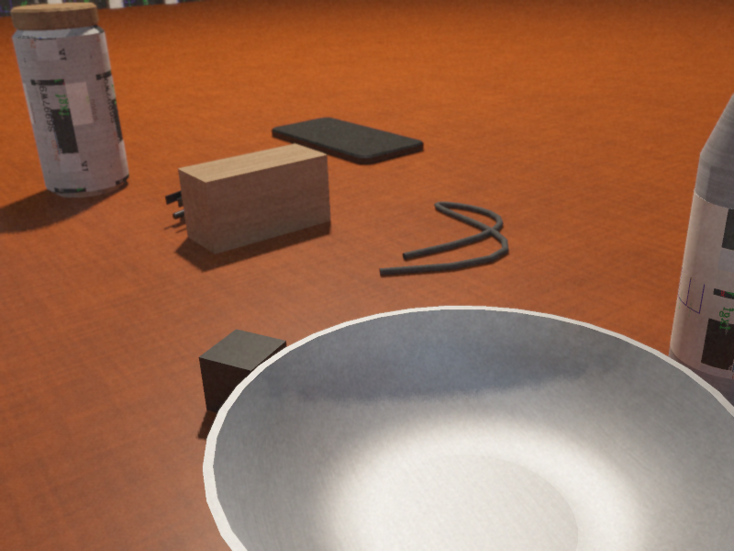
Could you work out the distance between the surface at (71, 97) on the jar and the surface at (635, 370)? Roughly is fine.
47 centimeters
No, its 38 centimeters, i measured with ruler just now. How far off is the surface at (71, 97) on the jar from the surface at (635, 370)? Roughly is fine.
38 centimeters
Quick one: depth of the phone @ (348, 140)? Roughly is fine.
58 centimeters
